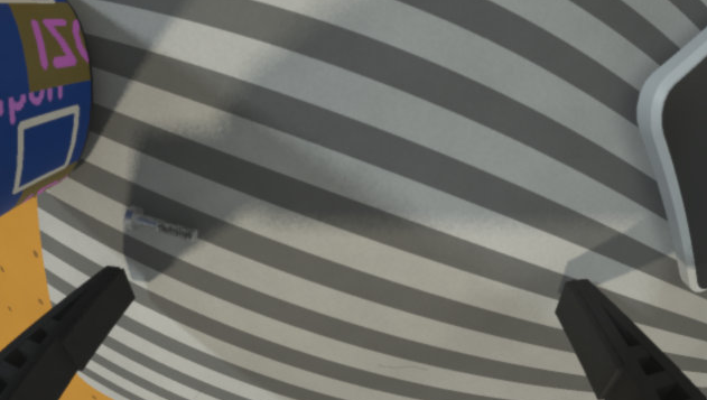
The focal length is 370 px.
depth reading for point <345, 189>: 0.075 m
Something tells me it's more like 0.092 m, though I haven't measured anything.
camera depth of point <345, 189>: 0.075 m
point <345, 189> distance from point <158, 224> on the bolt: 0.044 m
